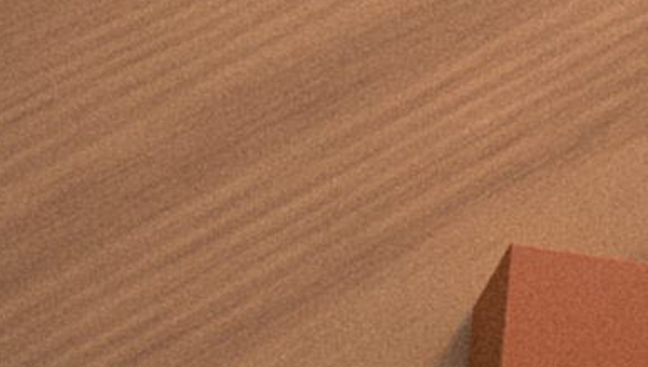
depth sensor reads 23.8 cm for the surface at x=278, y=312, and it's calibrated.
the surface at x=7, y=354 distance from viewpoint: 23.4 cm
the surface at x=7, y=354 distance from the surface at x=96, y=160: 6.4 cm
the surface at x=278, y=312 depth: 23.8 cm
